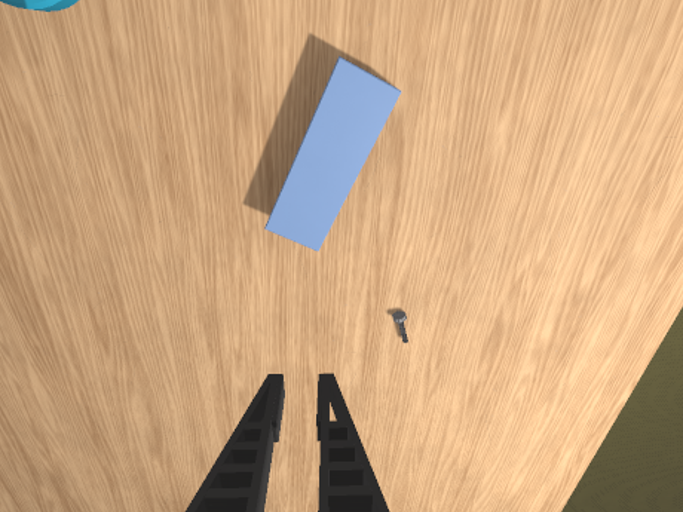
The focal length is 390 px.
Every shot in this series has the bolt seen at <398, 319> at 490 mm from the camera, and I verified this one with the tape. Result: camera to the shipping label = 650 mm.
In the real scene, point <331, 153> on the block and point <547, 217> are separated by 264 mm, point to point.
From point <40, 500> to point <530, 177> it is 960 mm.
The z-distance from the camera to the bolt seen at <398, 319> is 490 mm.
